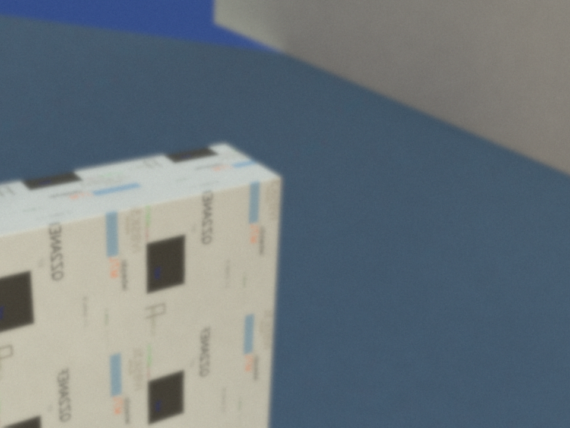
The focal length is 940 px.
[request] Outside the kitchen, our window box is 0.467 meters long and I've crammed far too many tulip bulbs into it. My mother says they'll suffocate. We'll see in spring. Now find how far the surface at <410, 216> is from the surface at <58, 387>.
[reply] ~2.703 meters
